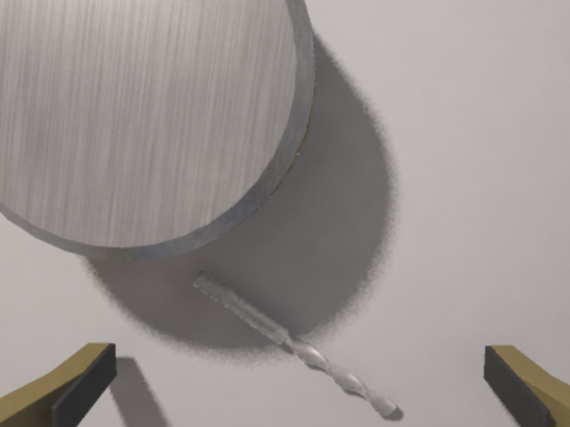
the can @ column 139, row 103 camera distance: 10.9 centimetres.
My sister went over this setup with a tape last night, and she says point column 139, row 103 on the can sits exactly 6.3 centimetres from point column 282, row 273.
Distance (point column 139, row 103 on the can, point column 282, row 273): 6.3 centimetres.
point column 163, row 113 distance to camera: 10.8 centimetres.
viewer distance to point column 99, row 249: 11.3 centimetres.
